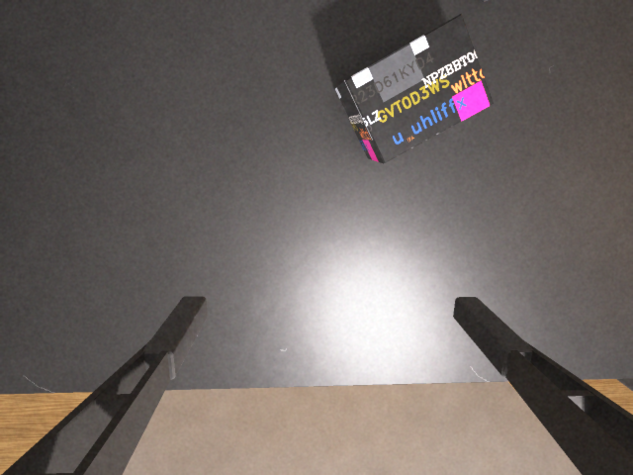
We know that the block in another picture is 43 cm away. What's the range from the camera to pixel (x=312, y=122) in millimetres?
246

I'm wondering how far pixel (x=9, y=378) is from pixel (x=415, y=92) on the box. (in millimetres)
362

